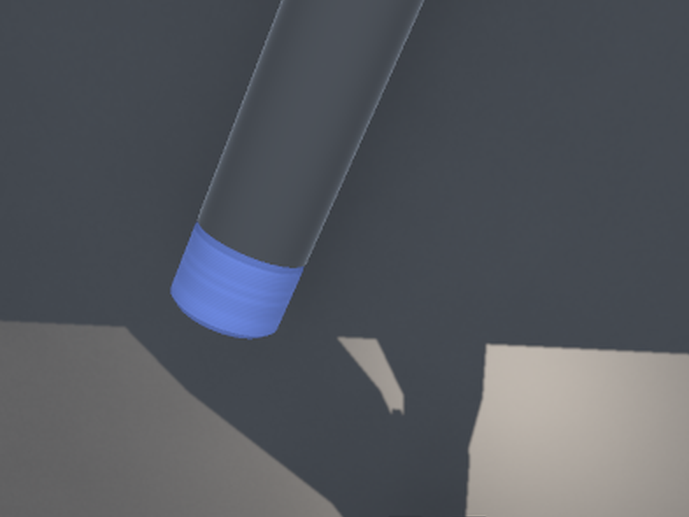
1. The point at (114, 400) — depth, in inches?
4
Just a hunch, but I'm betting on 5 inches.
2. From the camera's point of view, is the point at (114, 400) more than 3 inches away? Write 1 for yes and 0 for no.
1
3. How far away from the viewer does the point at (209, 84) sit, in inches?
4
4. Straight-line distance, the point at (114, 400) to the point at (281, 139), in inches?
2
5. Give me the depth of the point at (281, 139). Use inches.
3
